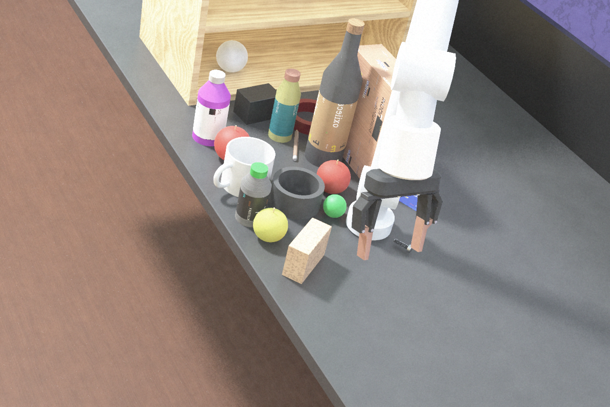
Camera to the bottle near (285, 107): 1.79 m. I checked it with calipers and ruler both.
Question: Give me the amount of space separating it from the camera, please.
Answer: 1.79 m.

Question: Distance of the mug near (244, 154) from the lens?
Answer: 1.72 m.

